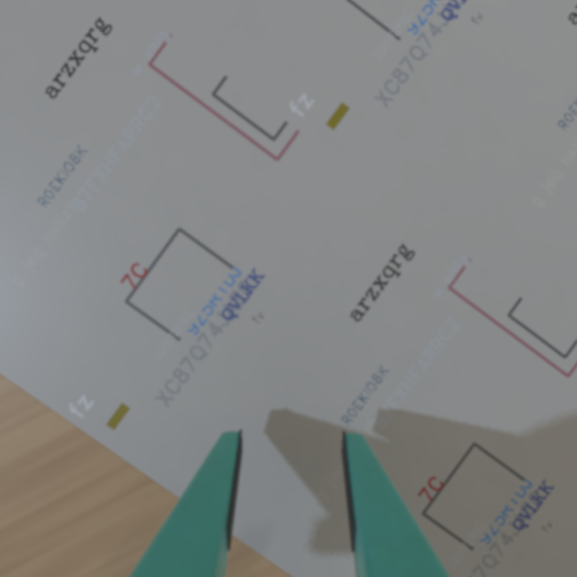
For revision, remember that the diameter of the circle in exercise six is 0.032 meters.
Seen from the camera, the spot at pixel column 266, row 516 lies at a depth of 0.15 meters.
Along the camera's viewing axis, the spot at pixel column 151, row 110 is 0.15 meters out.
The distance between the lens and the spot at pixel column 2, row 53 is 0.14 meters.
